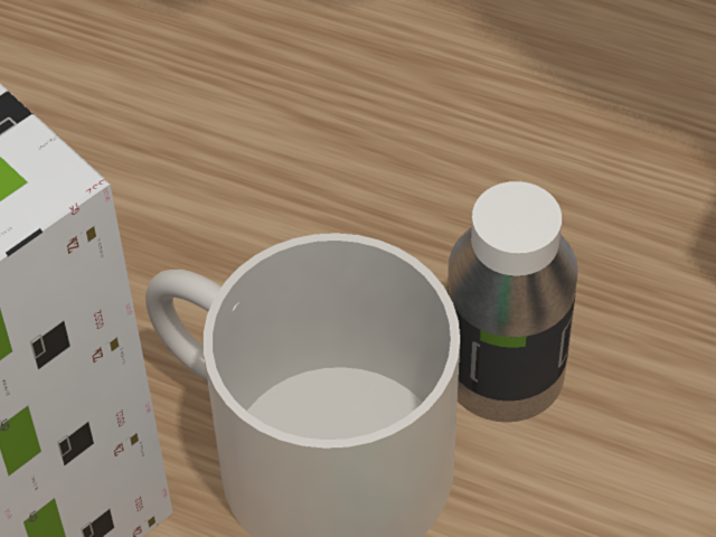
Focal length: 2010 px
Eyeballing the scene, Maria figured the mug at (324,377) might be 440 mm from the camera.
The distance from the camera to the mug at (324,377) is 749 mm.
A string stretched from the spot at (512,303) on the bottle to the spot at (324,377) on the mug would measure 96 mm.
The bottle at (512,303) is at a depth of 683 mm.
